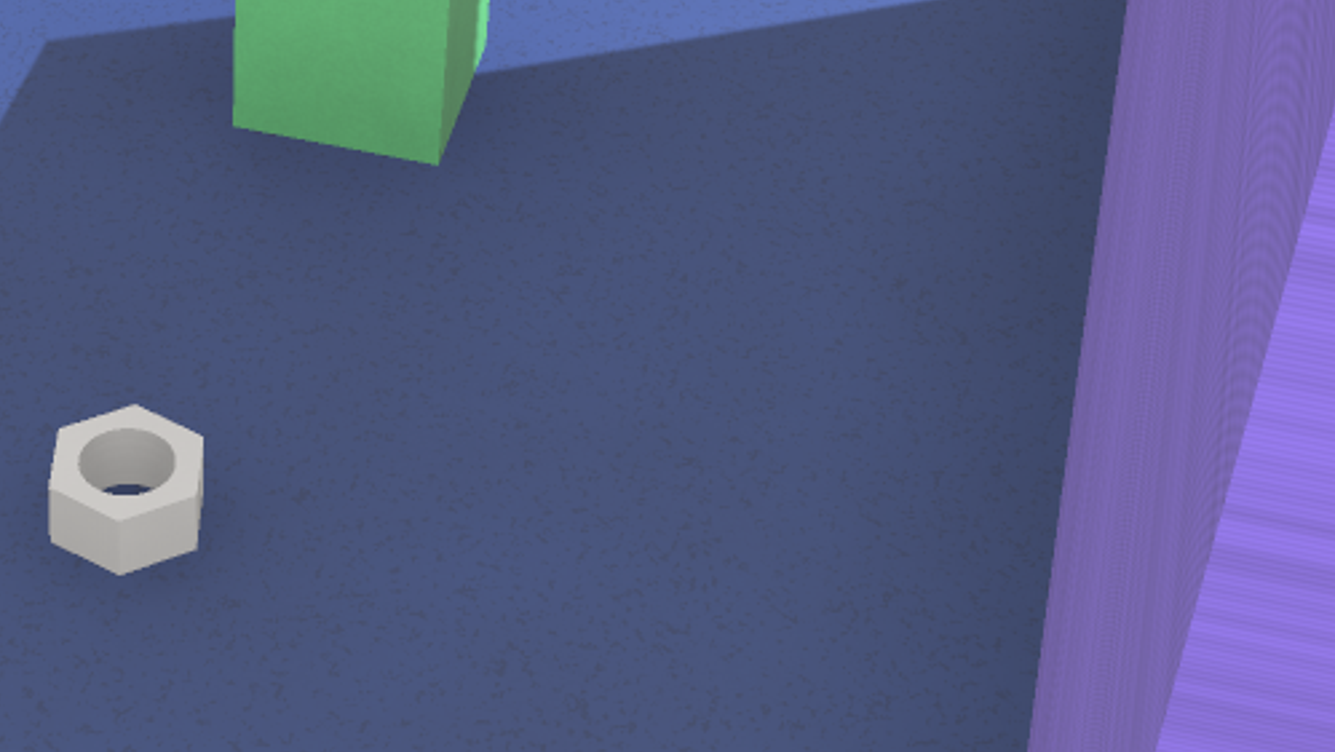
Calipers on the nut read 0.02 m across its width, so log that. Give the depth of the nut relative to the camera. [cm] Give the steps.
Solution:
Actual span = 2.0 cm (as stated)
Edge pixels: (49, 489), (201, 489)
Span in the image = 201 − 49 = 152 px
Focal length ≈ 3300 px
Distance from the camera = focal length × actual span ÷ span in the image = 3300 × 2.0 ÷ 152 = 43.4 cm
